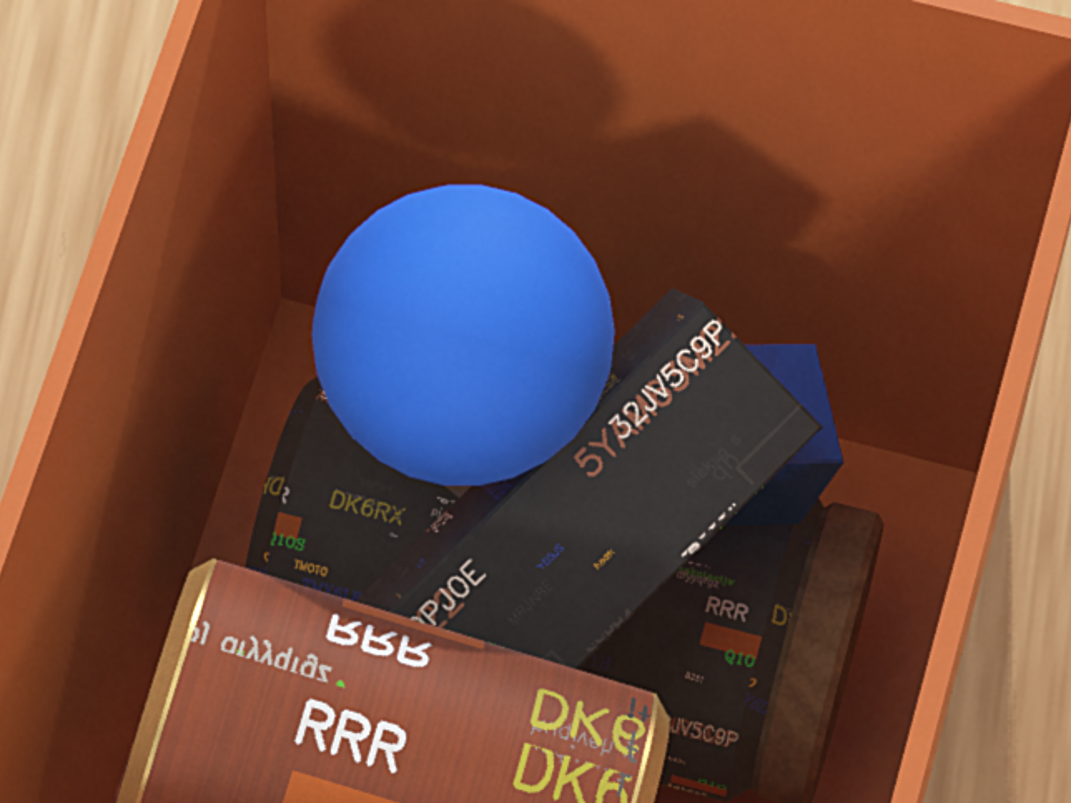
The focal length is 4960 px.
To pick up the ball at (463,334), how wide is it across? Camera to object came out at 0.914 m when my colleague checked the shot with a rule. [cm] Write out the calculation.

Distance from the camera ≈ 91.4 cm, as given
Endpoints: (313, 335), (612, 335)
Apparent span = 612 - 313 = 299 px
True span = distance from the camera × apparent span / focal length = 91.4 × 299 / 4960 = 5.5 cm
